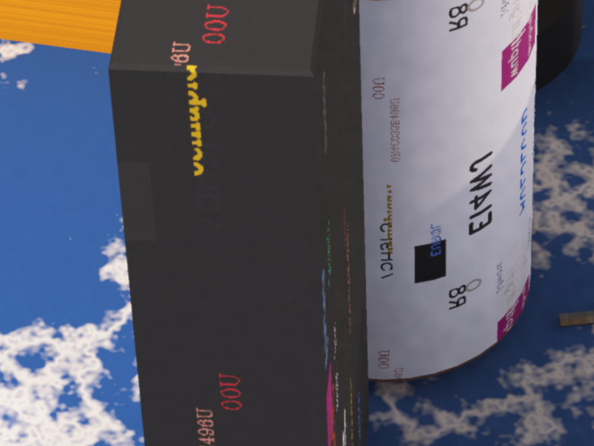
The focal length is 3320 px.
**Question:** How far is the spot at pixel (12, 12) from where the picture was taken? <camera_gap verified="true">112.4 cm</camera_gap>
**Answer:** 112.4 cm

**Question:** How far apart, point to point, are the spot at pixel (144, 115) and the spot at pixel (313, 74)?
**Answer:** ~4.2 cm

